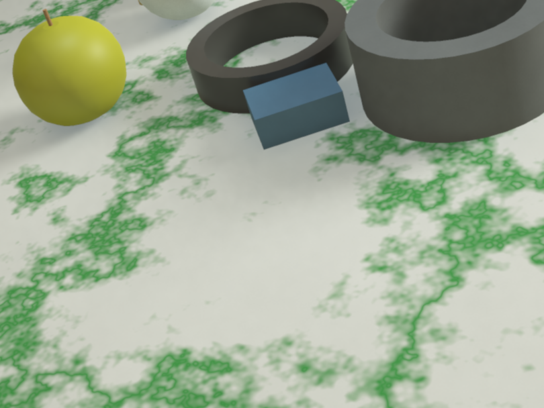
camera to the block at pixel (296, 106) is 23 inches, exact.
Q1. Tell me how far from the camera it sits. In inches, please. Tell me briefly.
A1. The block at pixel (296, 106) sits 23 inches from the camera.

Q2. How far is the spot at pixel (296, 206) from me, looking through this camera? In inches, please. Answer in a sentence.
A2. In camera coordinates, the spot at pixel (296, 206) has a depth of 21.4 inches.

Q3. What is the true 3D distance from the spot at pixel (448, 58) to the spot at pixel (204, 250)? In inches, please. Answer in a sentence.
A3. The direct distance between the spot at pixel (448, 58) and the spot at pixel (204, 250) works out to 6.5 inches.

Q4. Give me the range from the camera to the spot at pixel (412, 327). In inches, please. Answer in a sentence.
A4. The range from the camera to the spot at pixel (412, 327) is 17.6 inches.

